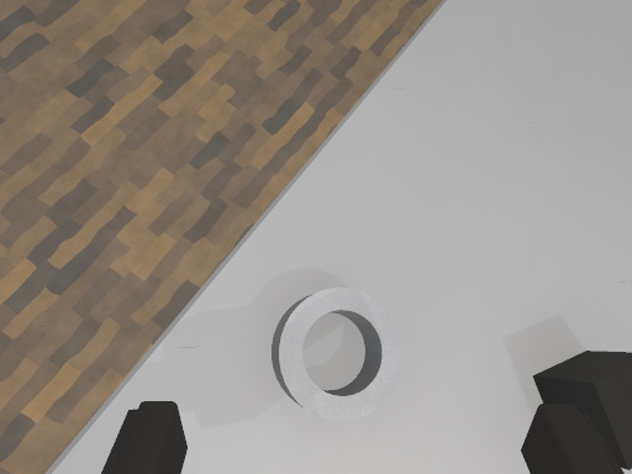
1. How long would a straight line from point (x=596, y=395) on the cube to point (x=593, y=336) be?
Approx. 54 millimetres
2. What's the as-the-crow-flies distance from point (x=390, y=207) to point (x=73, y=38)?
Approx. 1217 millimetres
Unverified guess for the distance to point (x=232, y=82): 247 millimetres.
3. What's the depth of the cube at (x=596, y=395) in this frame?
Approx. 176 millimetres
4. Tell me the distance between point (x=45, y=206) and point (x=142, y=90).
Approx. 371 millimetres
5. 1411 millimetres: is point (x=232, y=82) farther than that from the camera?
No
